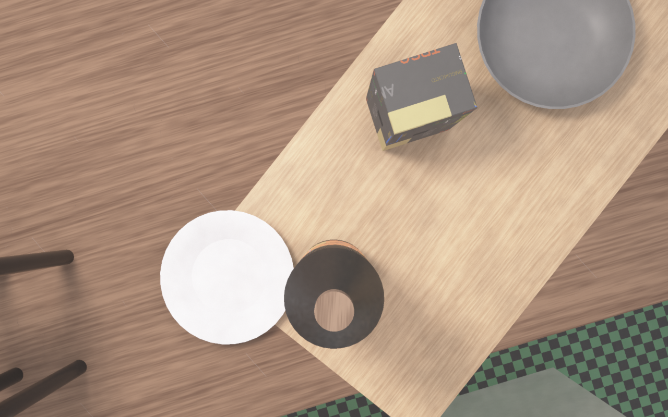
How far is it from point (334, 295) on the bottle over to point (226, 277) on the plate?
33.5 centimetres.
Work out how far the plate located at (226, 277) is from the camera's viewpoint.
78.4 centimetres.
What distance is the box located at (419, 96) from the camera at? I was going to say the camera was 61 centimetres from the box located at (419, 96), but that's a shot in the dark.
63.1 centimetres.
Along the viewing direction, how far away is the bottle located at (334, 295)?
47.8 centimetres.
